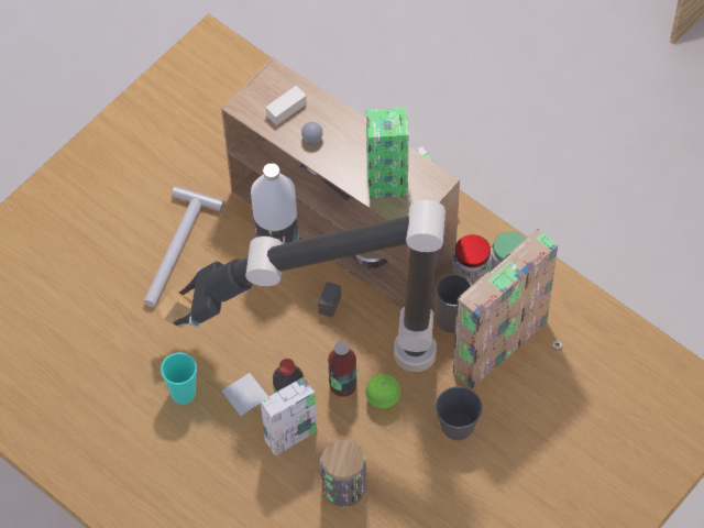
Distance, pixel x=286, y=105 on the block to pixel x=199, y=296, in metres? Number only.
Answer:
0.41
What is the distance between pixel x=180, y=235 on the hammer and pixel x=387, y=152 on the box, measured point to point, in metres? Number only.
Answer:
0.62
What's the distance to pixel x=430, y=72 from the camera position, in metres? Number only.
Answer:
5.44
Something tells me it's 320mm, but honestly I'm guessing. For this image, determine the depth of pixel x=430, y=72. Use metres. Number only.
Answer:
5.44
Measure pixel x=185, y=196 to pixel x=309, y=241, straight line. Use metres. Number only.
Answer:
0.57
